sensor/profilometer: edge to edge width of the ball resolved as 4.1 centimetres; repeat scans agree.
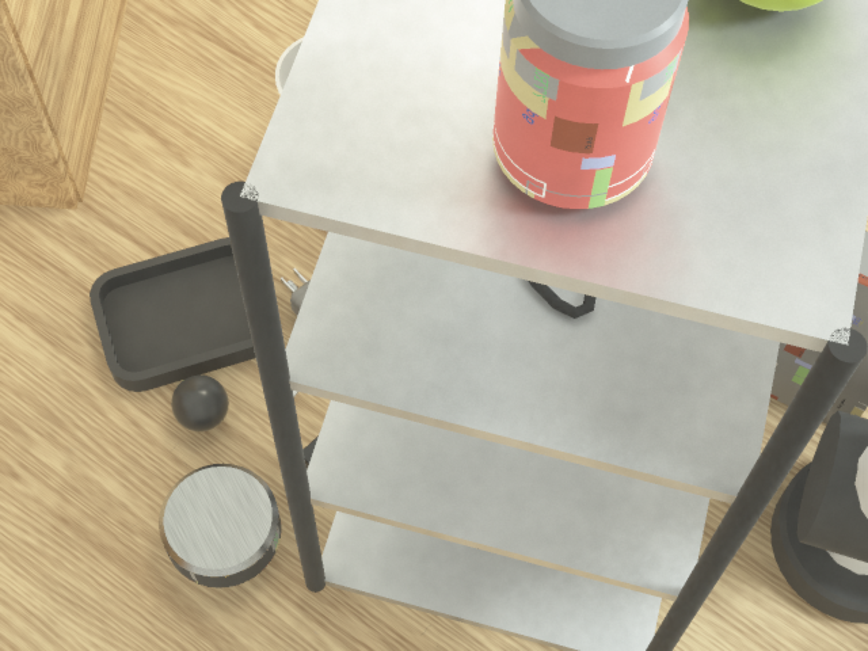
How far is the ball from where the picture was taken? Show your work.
Actual span ≈ 4.1 cm, as given
Opposite edges: (179, 423), (219, 384)
Span in the image = √((219 - 179)² + (423 - 384)²) = 56 px
Focal length ≈ 1390 px
Distance = focal length × actual span / span in the image = 1390 × 4.1 / 56 = 101.8 cm
